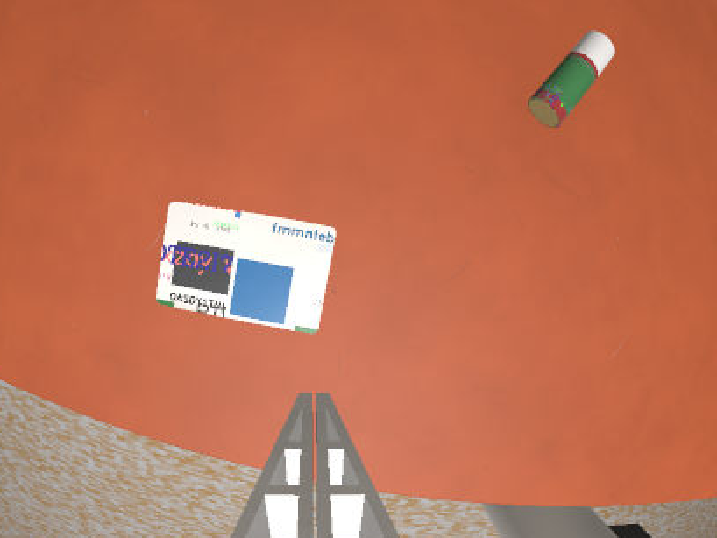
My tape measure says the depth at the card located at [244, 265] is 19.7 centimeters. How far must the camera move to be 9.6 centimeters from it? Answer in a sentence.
That would be 10.1 centimeters.
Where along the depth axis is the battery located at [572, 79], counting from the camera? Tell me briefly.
18.3 centimeters.
